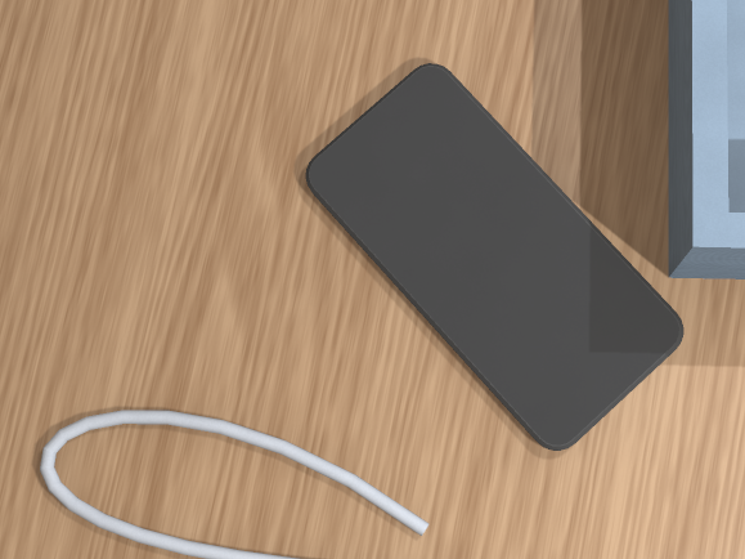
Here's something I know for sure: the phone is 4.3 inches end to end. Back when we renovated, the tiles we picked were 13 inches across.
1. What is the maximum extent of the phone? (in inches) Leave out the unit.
4.3
